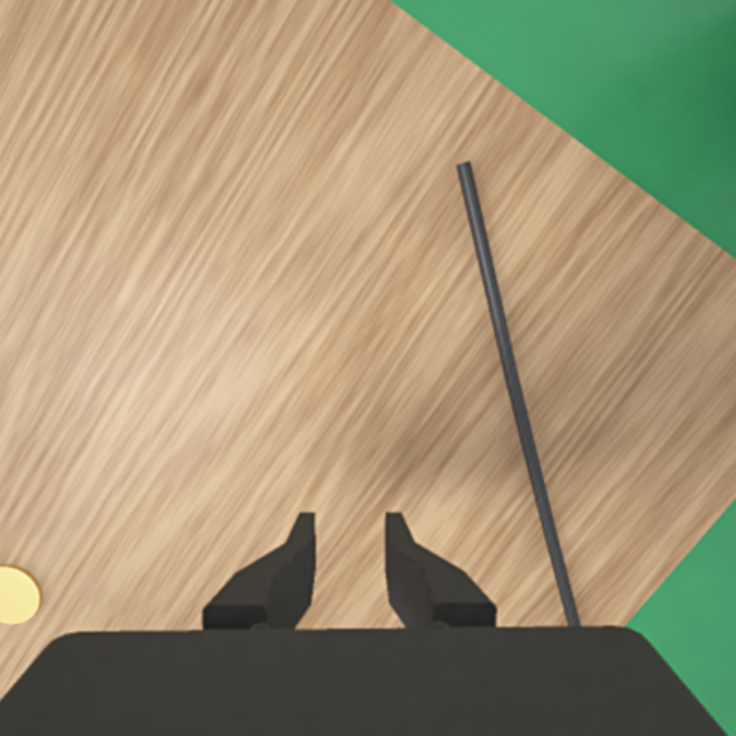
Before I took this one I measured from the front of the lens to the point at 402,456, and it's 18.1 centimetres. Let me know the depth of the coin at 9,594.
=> 18.9 centimetres
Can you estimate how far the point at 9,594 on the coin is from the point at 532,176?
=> 25.4 centimetres
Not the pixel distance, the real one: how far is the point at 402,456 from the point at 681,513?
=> 10.9 centimetres
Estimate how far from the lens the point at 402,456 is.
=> 18.1 centimetres
